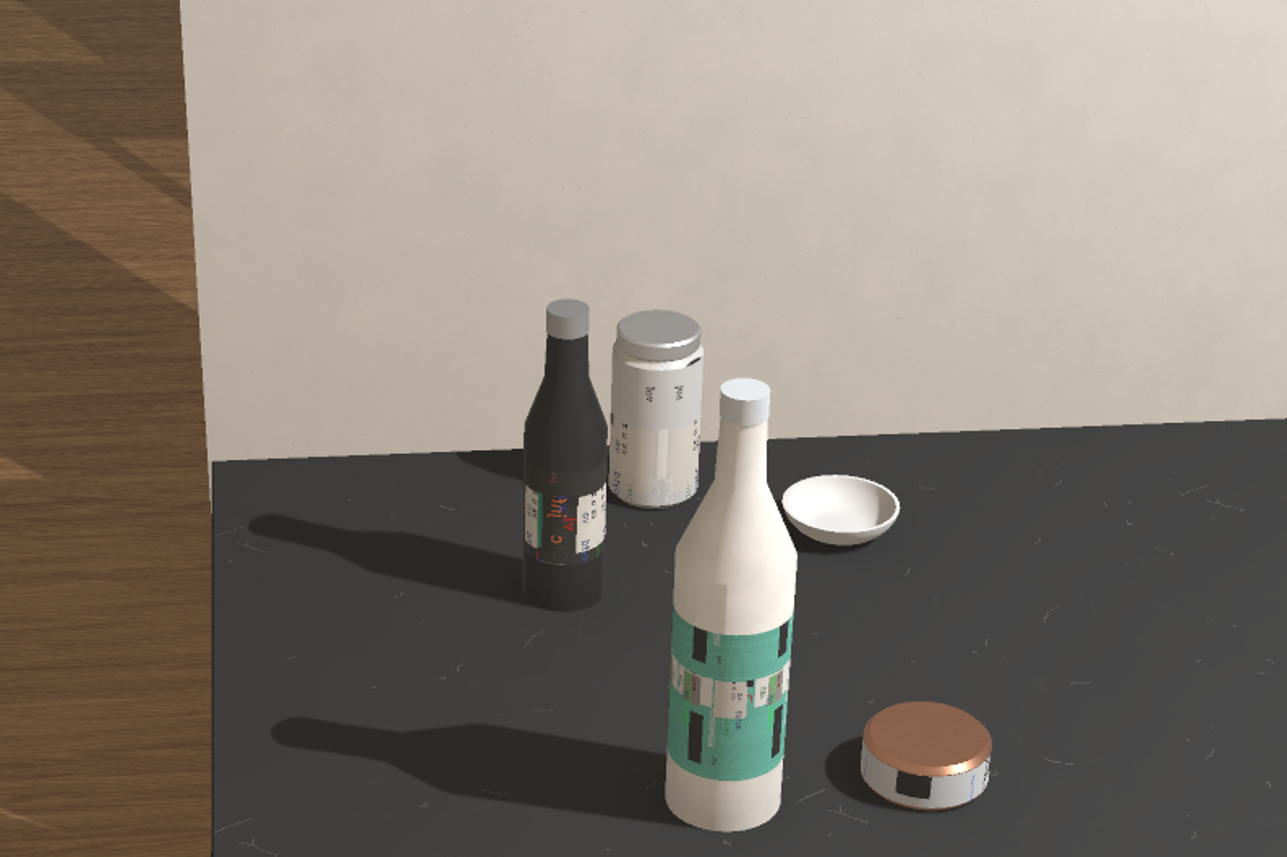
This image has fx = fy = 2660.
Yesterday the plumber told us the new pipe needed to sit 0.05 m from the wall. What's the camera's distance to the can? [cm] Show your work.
Actual size ≈ 8.4 cm
Endpoints: (861, 755), (991, 755)
Size in the image = 991 - 861 = 130 px
Depth = focal length × actual size / size in the image = 2660 × 8.4 / 130 = 171.9 cm
